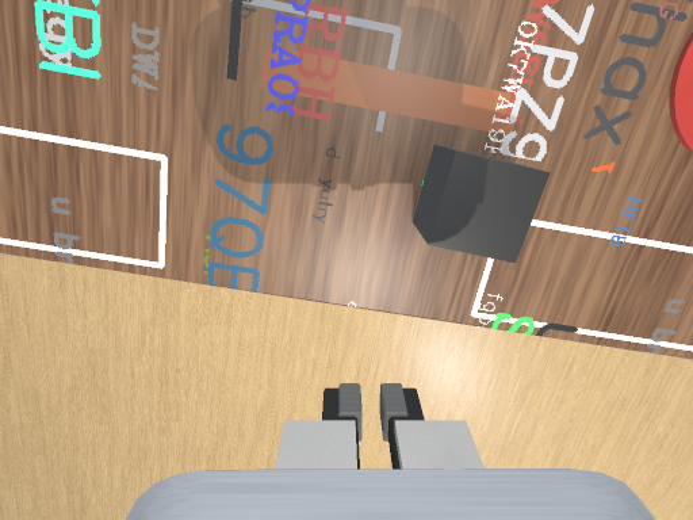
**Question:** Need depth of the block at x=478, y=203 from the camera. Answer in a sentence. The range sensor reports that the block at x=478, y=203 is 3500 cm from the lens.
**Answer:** I think there's been a mix-up: it looks like 19.6 cm, not 3500 cm.

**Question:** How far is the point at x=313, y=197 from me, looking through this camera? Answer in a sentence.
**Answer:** It's roughly 24.1 cm from the lens.

